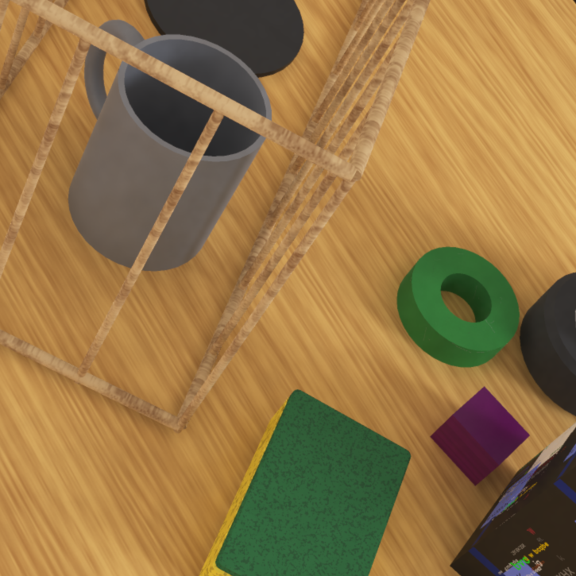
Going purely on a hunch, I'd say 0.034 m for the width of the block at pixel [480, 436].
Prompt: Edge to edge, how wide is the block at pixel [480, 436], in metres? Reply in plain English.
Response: I'd estimate 0.039 m.

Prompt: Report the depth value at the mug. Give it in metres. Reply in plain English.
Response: About 0.613 m.

